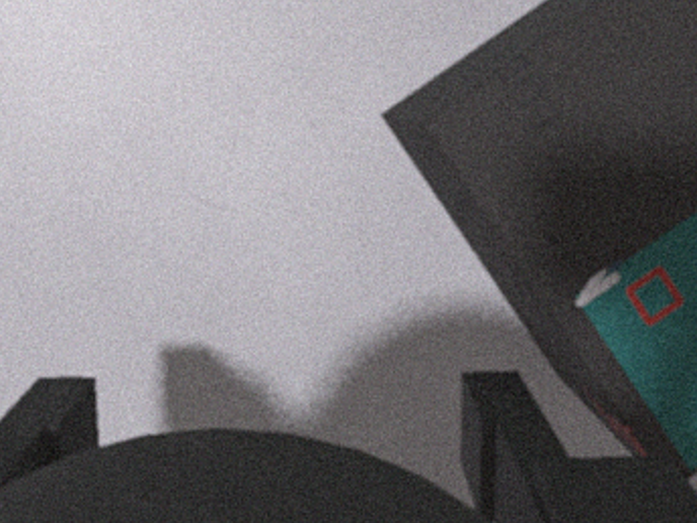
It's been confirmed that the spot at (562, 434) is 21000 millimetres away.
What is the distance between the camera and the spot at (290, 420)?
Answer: 208 millimetres
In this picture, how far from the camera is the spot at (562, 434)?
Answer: That 21000 millimetres doesn't fit this picture. I'd estimate 214 millimetres.
